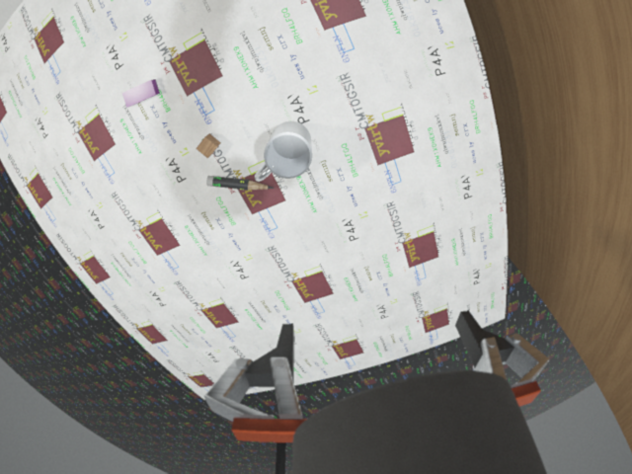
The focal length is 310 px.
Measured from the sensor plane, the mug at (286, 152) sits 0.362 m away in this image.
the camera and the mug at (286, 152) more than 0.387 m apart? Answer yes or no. No
